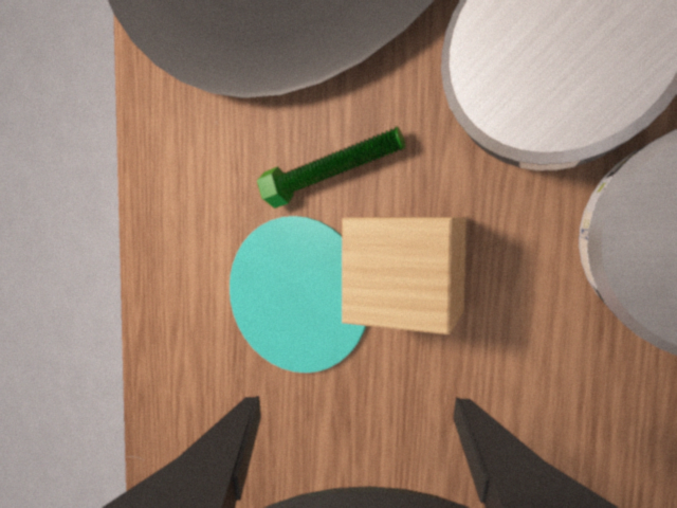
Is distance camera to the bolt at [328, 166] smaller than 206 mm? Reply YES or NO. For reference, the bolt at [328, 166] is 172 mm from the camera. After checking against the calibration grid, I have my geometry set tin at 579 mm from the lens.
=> YES
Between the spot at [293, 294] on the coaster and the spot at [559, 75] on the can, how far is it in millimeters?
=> 129 mm
